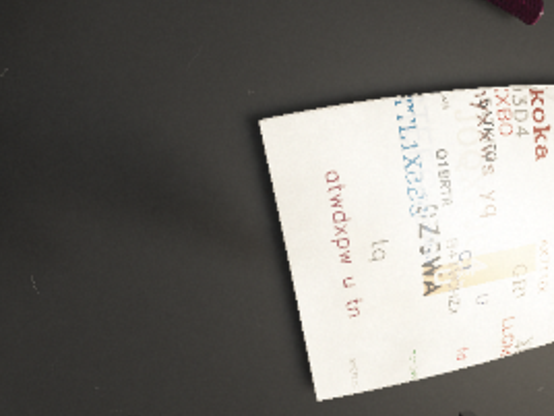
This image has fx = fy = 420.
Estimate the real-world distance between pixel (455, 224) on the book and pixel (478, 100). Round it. 0.06 m
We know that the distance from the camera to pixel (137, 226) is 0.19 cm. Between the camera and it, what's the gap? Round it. Roughly 0.19 m. The 0.19 cm figure must have the wrong number or unit.
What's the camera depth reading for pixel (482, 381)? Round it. 0.22 m
